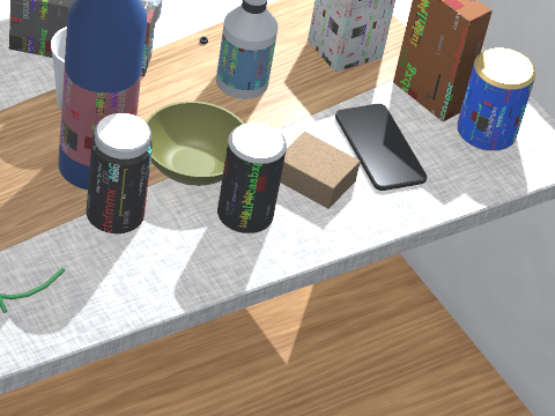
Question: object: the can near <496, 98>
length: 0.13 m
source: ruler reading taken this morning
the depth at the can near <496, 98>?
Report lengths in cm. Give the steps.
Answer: True size = 13.0 cm, as given
Edges: (482, 149), (510, 50)
Size in pixels = √((510 − 482)² + (149 − 50)²) = 103 px
Focal length ≈ 1810 px
Distance = focal length × true size / size in pixels = 1810 × 13.0 / 103 = 228.4 cm
